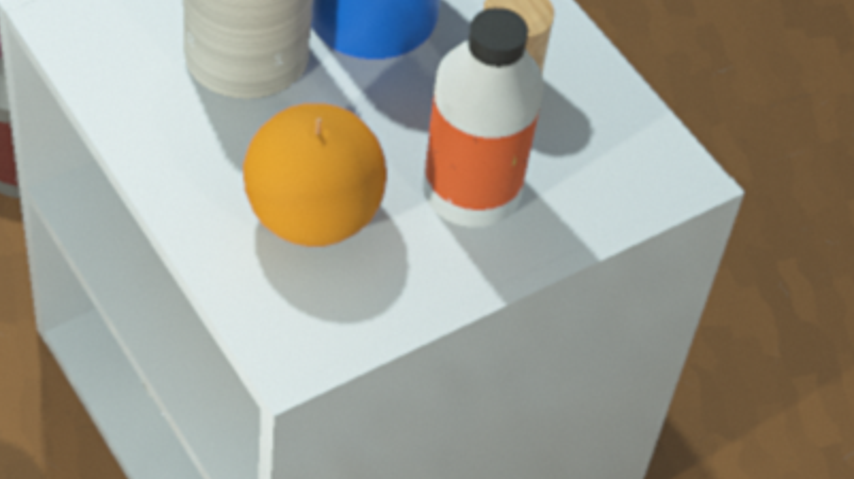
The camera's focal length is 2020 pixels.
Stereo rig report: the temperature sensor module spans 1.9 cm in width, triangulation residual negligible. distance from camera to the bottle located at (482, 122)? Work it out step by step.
Real size ≈ 5.5 cm
Edge pixels: (432, 109), (535, 124)
Apparent size = √((535 − 432)² + (124 − 109)²) = 104 px
Depth = focal length × real size ÷ apparent size = 2020 × 5.5 ÷ 104 = 106.8 cm
